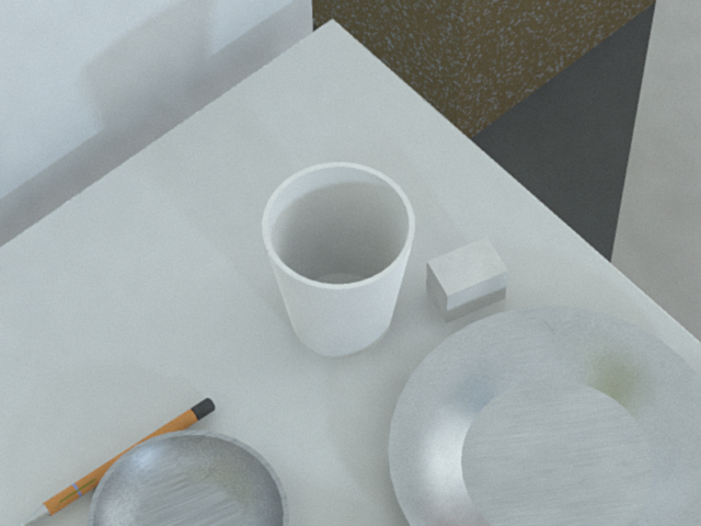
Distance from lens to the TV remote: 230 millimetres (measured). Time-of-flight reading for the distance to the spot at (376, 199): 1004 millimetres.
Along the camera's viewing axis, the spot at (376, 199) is 1004 millimetres out.
